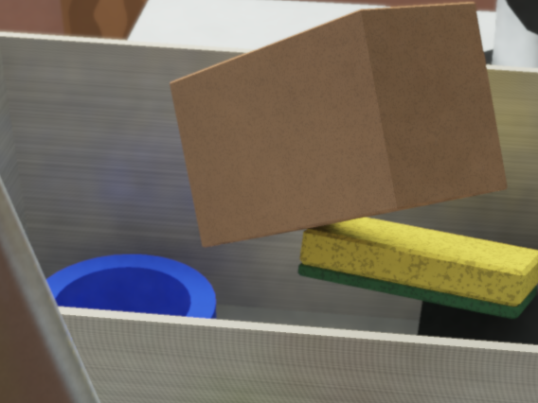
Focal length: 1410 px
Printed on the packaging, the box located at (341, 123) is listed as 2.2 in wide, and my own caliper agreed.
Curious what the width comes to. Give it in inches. 2.2 in
